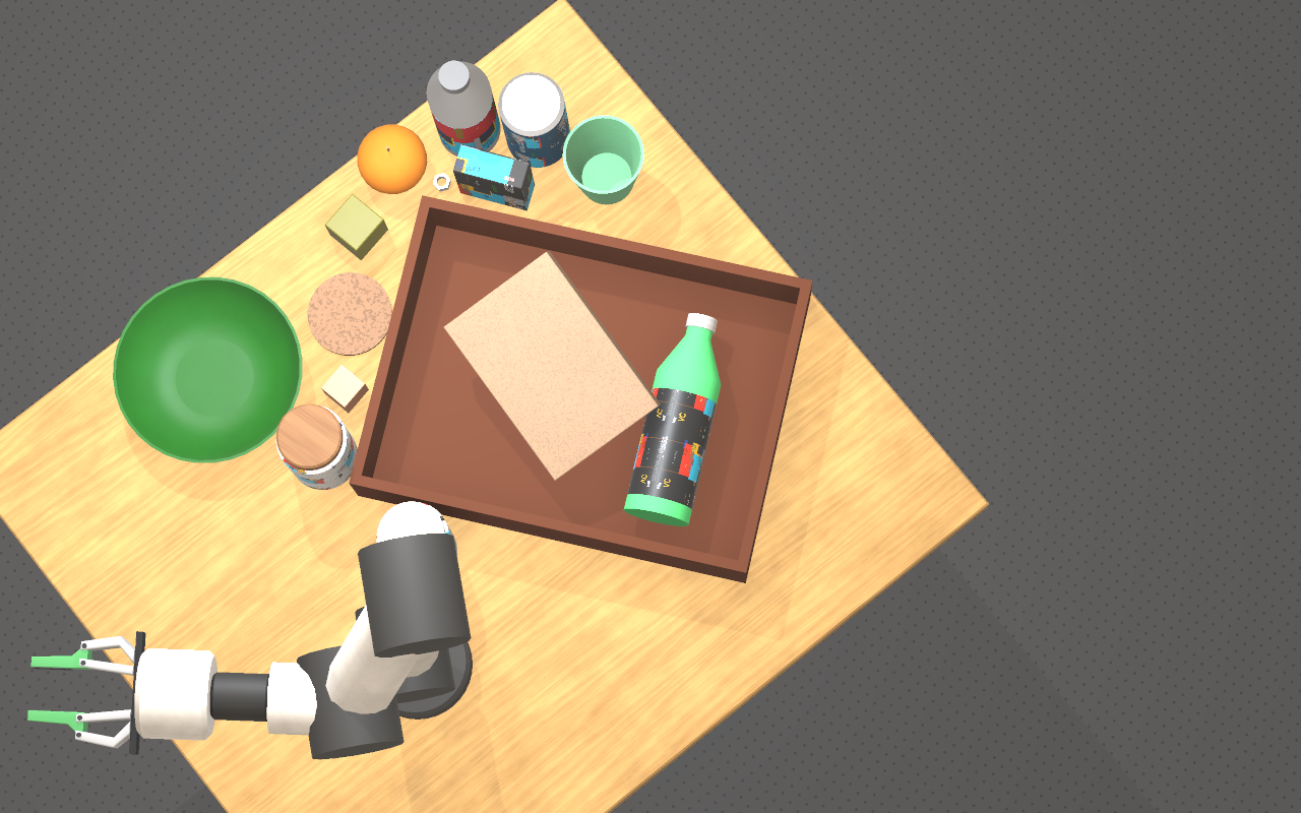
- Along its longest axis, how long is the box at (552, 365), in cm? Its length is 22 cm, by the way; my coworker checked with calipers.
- 22 cm
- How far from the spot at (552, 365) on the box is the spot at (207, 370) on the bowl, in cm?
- approx. 43 cm
